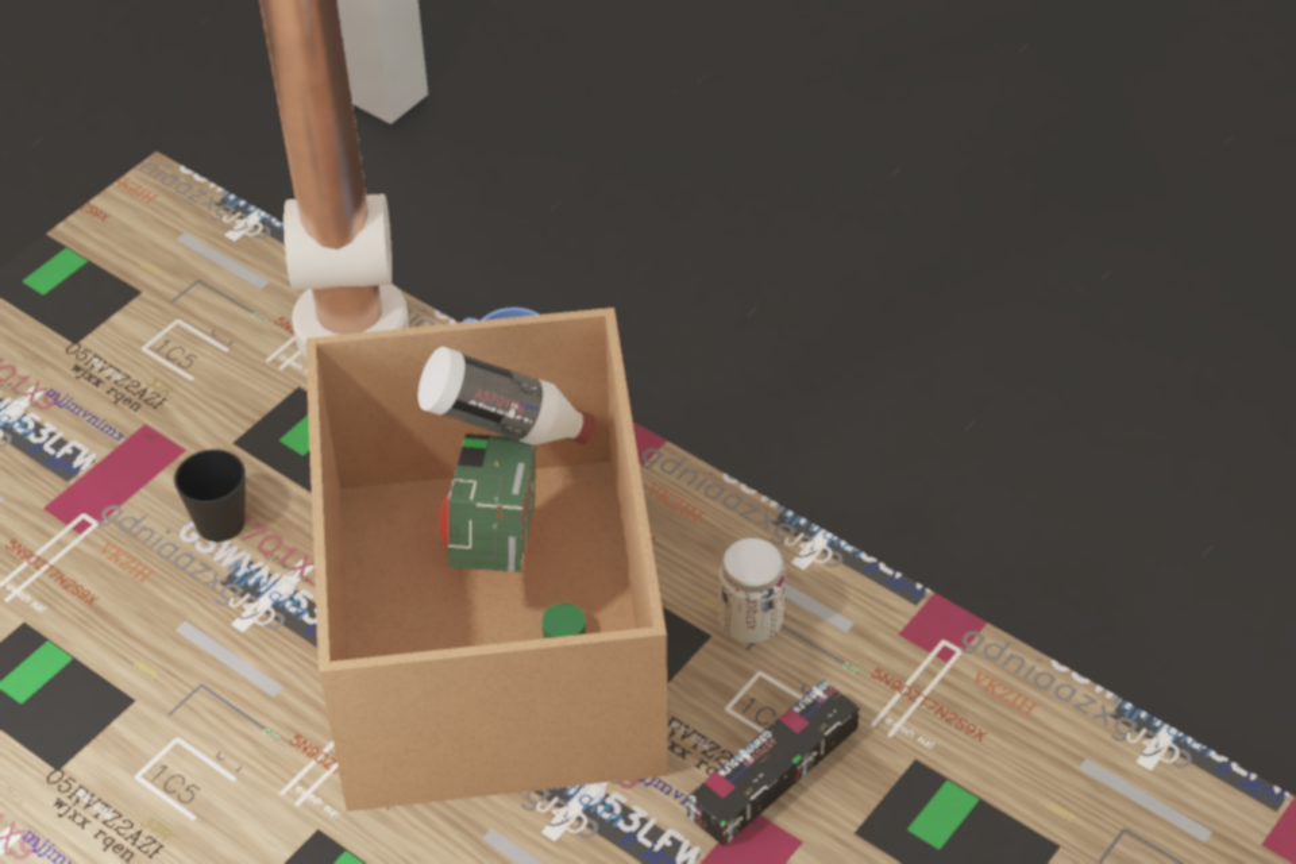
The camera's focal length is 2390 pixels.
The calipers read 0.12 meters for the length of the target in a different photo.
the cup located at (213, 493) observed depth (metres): 2.45
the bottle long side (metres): 0.18
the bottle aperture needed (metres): 0.06
